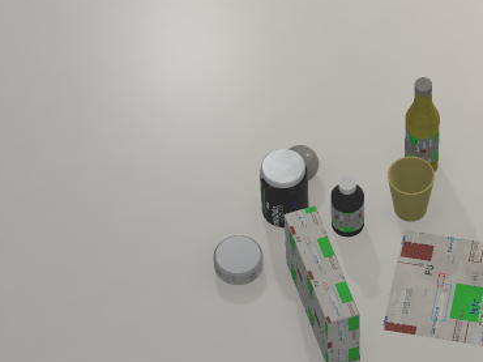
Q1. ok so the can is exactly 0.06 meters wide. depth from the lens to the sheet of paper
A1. Roughly 3.12 meters

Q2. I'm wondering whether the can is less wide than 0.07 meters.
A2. Yes

